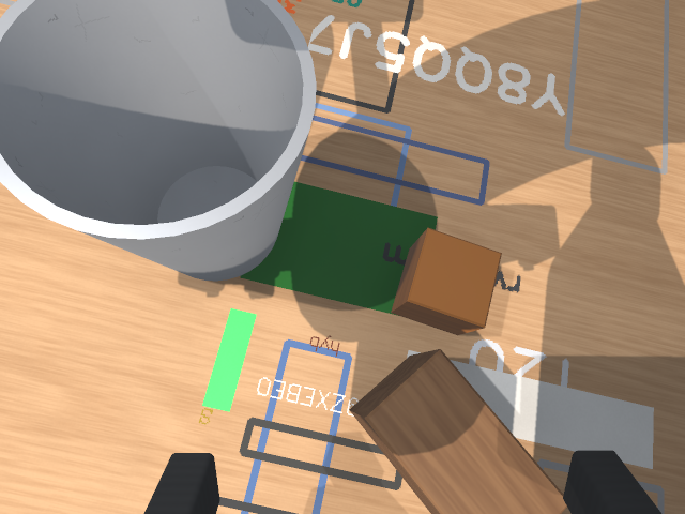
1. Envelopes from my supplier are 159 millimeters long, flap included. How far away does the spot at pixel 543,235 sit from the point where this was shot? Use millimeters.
198
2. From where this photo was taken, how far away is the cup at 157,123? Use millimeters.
153
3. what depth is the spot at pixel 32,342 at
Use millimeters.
164
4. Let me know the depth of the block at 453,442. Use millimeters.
132
